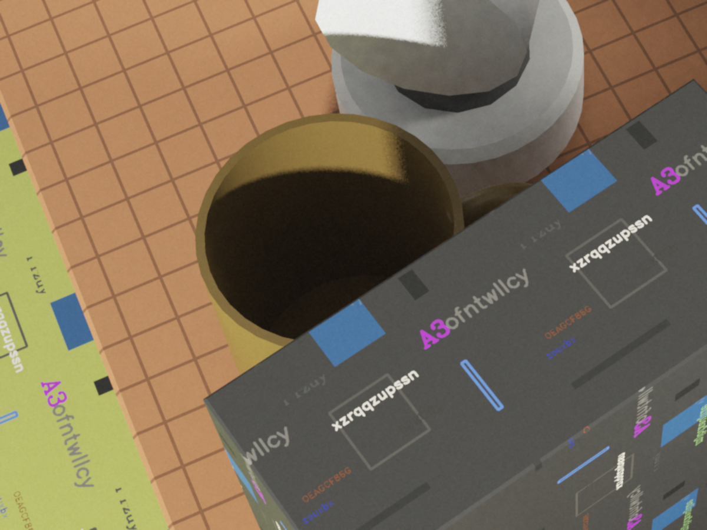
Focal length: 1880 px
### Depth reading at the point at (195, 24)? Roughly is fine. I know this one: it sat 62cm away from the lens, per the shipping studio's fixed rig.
62cm

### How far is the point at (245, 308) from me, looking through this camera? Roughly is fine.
53cm

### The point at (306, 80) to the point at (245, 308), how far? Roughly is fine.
10cm

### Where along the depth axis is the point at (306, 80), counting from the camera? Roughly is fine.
61cm

